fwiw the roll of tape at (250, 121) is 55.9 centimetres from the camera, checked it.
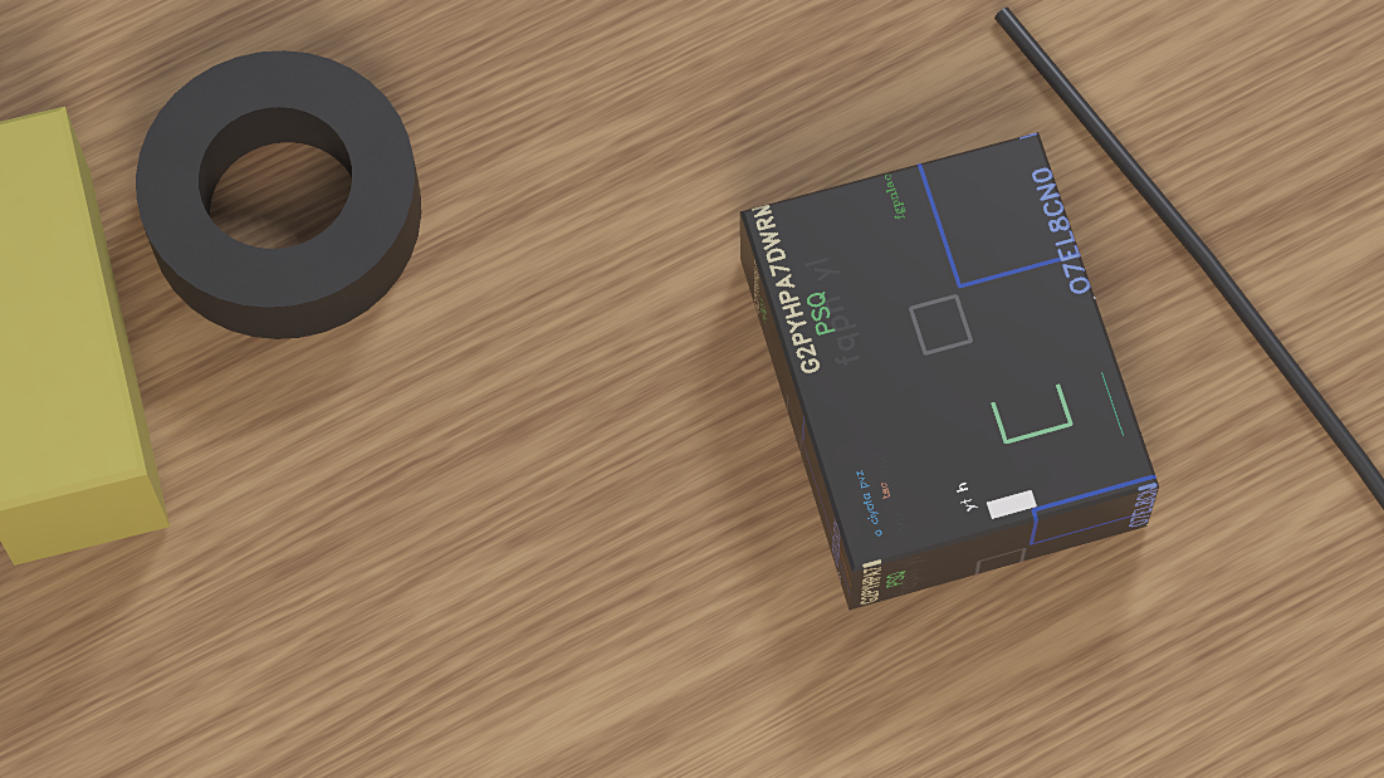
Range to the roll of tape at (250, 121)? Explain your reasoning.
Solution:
Depth = 55.9 cm, as given
No estimate is needed, so the answer is 55.9 cm.
